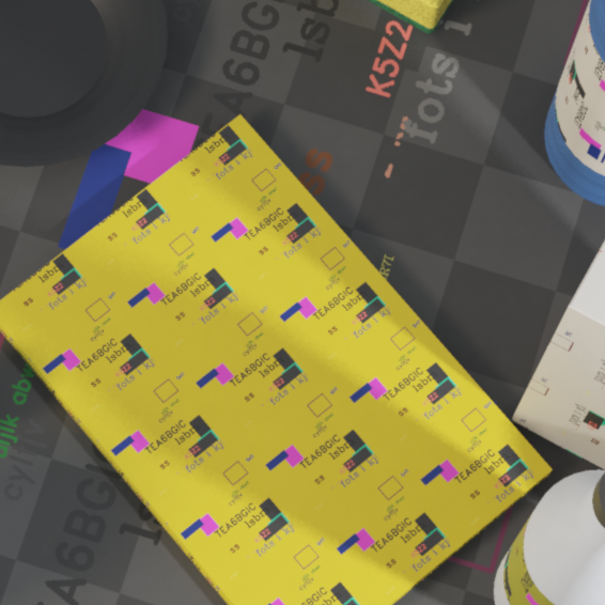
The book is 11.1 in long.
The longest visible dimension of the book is 11.1 in.
